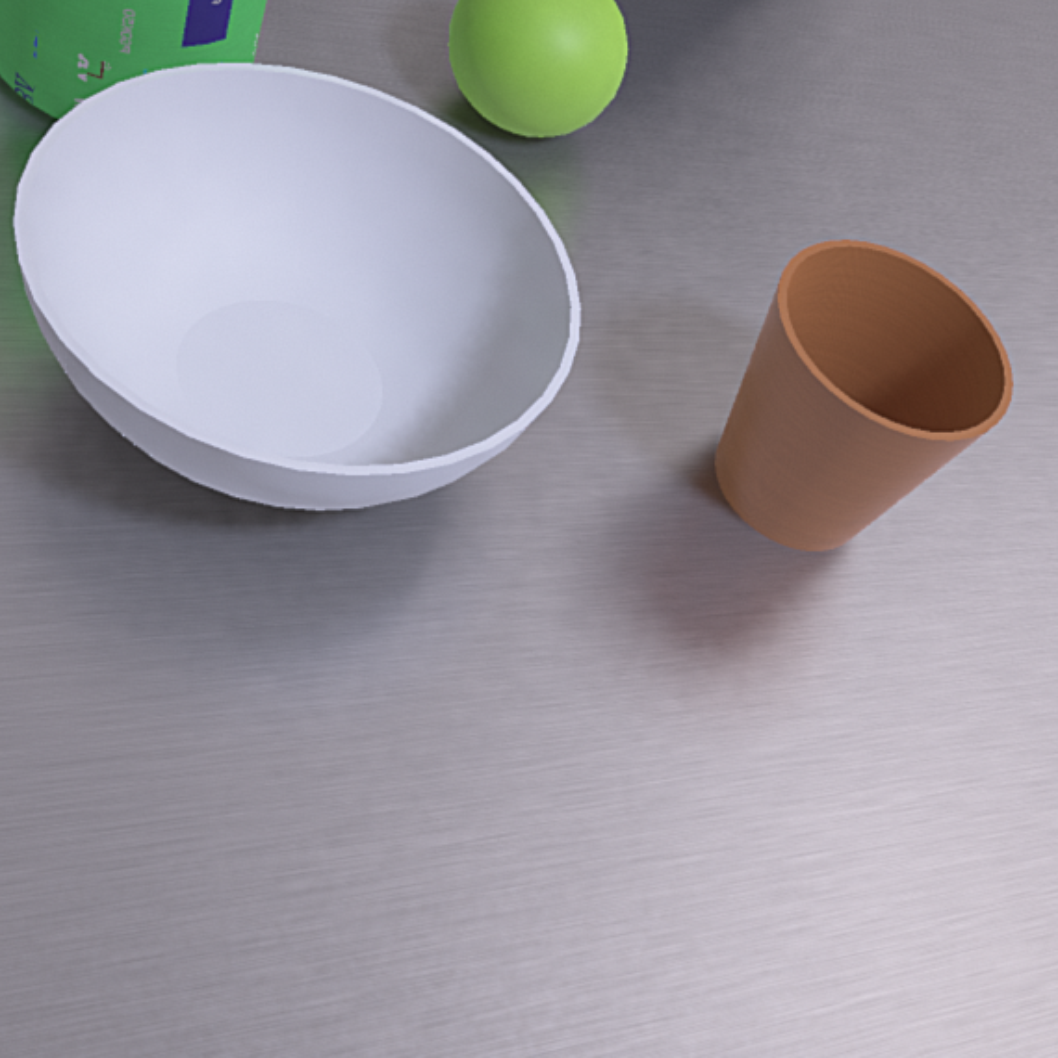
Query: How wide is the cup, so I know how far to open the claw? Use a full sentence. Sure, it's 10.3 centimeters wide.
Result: The span of the cup from edge to edge is 10.3 centimeters.
